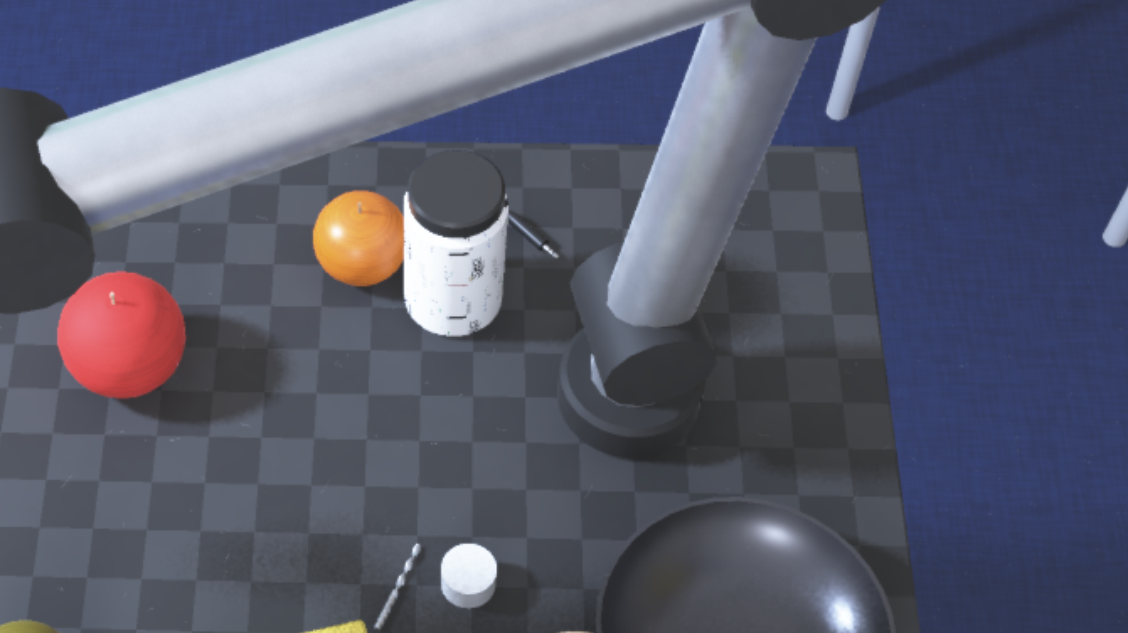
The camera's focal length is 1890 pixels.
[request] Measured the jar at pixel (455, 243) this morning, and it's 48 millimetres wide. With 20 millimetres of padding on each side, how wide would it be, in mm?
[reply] 88 millimetres
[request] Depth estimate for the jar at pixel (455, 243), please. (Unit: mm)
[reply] 905 millimetres
